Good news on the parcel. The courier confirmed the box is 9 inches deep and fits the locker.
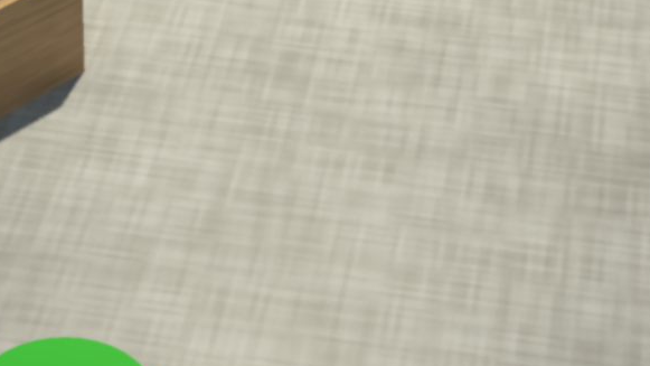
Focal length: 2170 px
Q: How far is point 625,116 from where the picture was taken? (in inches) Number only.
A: 30.5
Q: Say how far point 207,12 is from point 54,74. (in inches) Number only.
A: 2.9
